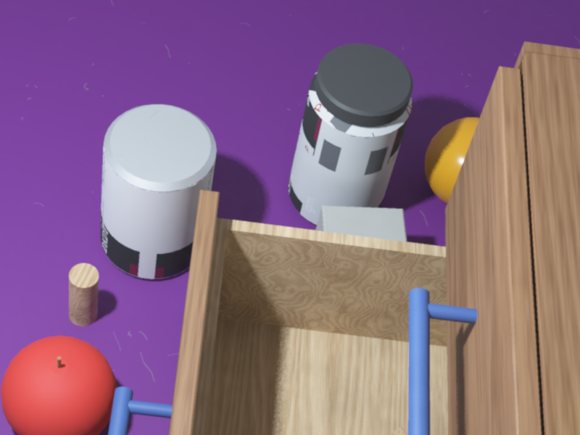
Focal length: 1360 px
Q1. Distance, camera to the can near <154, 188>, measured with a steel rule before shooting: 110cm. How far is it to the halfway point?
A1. 55cm

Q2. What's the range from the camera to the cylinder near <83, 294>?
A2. 113.1cm

